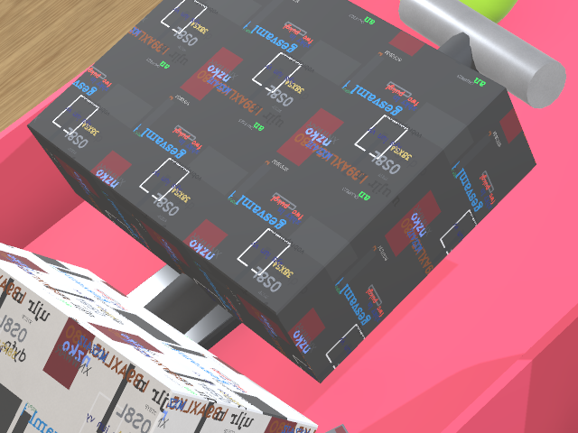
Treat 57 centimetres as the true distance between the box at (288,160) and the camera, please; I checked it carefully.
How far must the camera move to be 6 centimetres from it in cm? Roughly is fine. 51 centimetres
